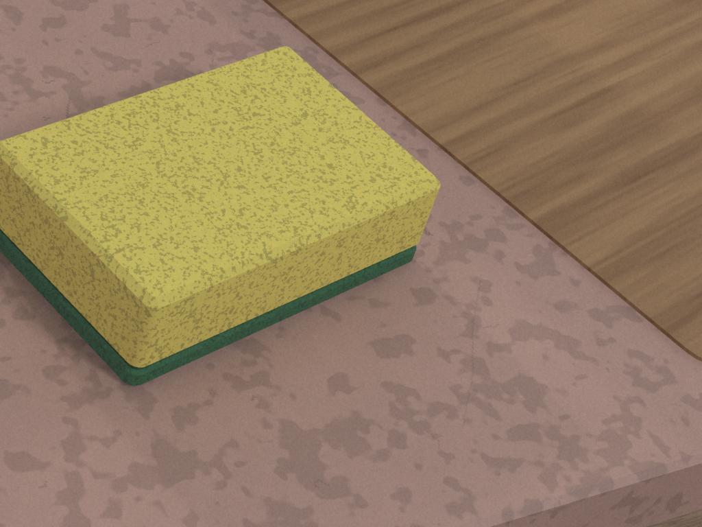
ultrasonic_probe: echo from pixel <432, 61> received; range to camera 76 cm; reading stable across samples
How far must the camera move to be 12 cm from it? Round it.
64 cm
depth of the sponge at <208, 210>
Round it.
roughly 61 cm
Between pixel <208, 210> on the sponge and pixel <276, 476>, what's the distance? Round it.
roughly 9 cm
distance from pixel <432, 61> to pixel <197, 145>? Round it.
roughly 16 cm
